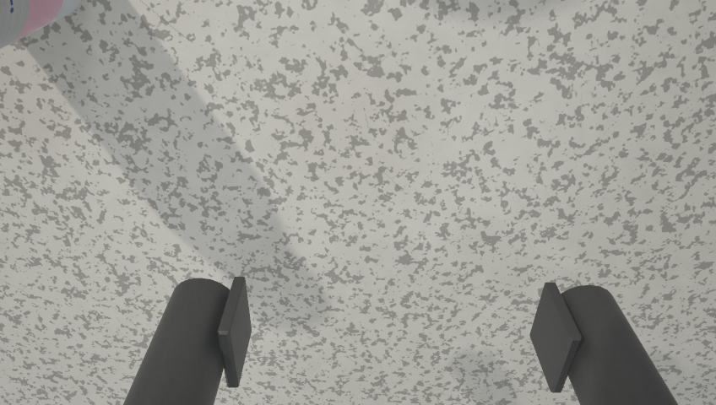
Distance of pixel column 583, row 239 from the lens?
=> Around 224 mm
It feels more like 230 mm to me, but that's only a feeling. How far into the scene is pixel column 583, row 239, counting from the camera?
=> Around 224 mm
